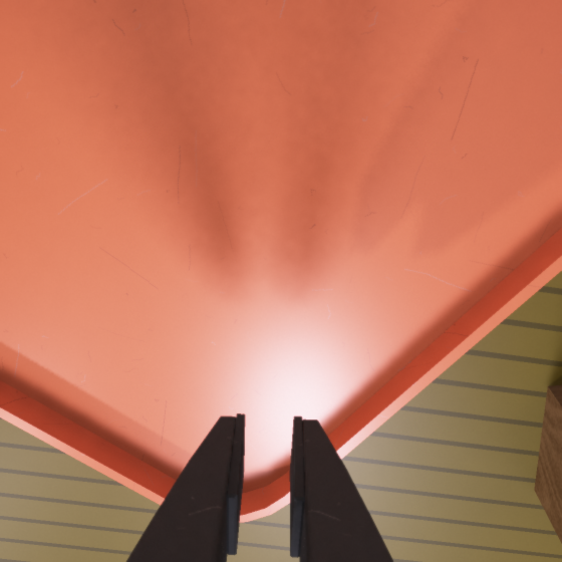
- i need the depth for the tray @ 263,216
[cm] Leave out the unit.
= 12.6
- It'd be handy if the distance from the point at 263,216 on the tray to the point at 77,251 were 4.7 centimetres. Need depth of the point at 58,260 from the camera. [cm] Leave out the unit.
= 13.1
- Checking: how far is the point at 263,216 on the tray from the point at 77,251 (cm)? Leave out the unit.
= 4.5
